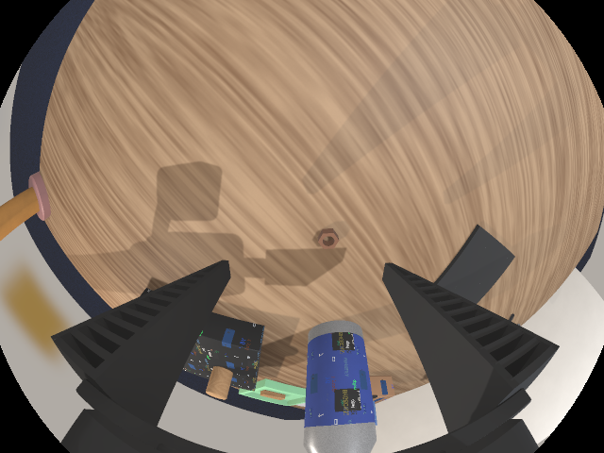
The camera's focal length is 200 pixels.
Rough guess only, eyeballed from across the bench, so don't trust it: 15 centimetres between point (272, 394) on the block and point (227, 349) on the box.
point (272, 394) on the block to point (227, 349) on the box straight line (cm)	28
